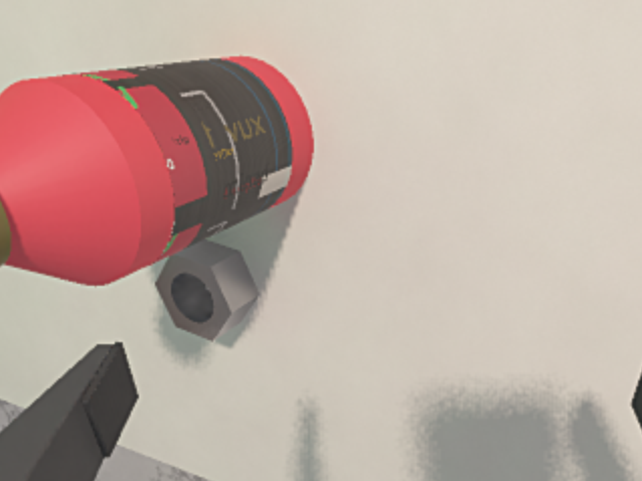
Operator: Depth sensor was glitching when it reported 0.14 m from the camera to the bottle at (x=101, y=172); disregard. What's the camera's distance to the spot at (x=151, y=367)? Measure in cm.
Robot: About 34.8 centimetres
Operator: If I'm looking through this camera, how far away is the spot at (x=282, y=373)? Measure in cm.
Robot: About 29.5 centimetres
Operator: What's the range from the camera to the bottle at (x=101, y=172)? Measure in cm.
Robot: About 16.7 centimetres
